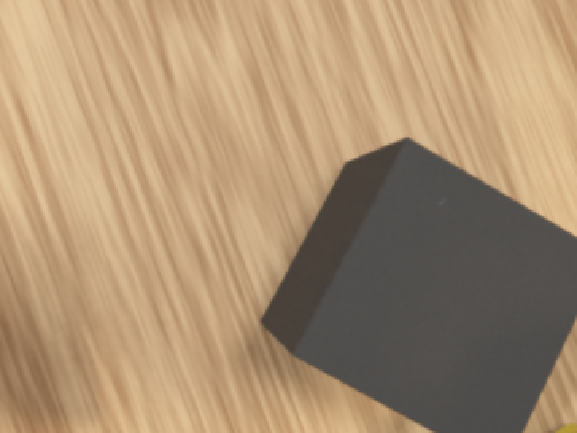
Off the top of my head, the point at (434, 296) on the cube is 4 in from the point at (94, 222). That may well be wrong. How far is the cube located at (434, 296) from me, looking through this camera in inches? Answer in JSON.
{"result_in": 4}

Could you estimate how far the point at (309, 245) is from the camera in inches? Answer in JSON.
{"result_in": 6}

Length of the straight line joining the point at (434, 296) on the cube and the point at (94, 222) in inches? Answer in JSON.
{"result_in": 3}

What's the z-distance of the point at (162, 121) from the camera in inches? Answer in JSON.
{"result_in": 6}

